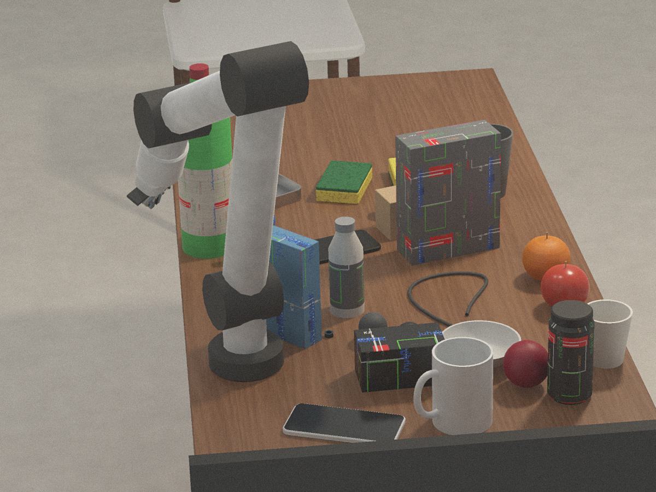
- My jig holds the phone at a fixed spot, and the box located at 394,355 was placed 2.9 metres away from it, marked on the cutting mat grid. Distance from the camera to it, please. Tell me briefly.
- 2.9 metres from the camera.
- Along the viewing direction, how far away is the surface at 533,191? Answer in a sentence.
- That's 3.52 metres.
